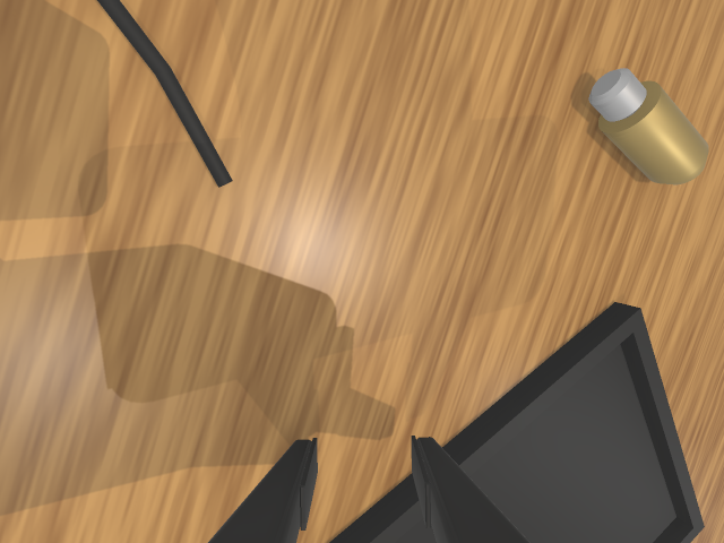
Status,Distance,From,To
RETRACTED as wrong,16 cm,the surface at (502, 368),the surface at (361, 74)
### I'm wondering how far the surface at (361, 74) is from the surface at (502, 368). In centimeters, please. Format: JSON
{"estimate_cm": 11.6}

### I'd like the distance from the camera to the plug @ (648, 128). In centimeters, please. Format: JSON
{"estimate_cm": 13.3}

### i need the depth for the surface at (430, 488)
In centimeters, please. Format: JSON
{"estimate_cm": 9.4}

